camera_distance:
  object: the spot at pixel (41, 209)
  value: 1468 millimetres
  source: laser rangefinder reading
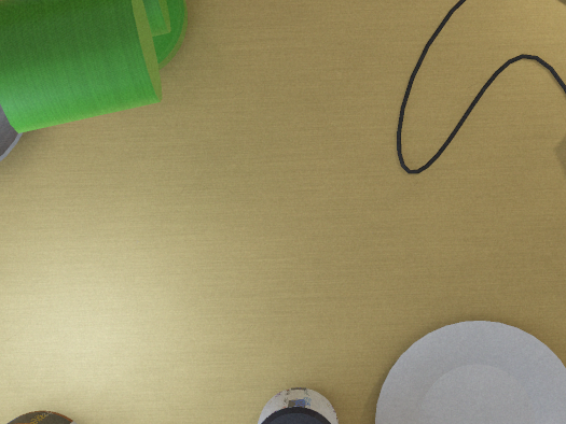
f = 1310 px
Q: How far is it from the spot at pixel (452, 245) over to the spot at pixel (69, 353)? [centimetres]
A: 44.3 centimetres
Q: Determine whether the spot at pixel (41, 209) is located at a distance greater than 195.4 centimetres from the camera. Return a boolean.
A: false
